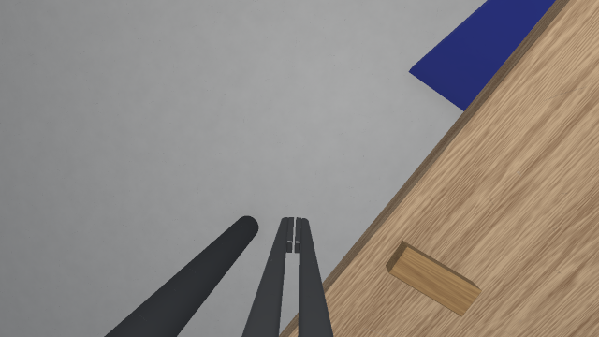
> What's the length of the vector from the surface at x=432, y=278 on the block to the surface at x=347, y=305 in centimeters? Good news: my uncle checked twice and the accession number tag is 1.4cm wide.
8.3
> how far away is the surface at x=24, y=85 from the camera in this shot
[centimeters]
103.1
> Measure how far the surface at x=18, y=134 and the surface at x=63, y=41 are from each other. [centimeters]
43.9
